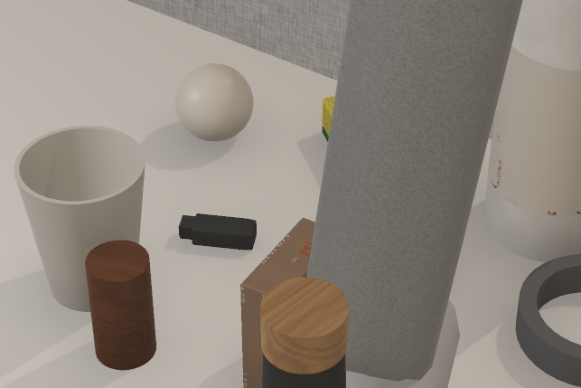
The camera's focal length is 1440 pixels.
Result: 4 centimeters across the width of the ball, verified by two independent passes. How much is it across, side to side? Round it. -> 4 centimeters
